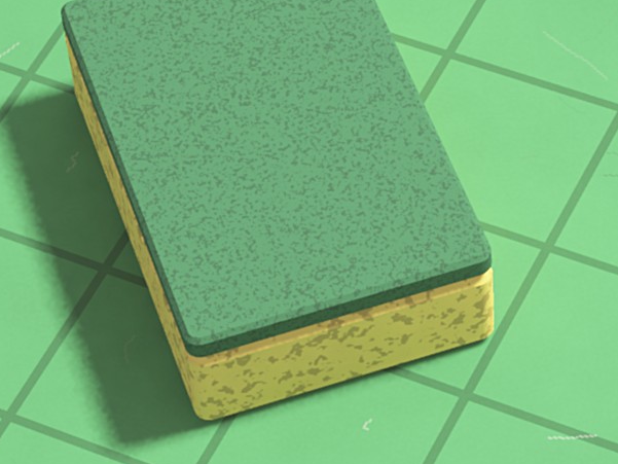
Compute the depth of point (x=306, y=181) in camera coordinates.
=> That's 634 mm.
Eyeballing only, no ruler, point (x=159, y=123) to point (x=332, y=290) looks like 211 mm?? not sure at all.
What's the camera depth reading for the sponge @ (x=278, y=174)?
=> Around 636 mm.
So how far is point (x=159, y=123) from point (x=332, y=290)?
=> About 56 mm apart.
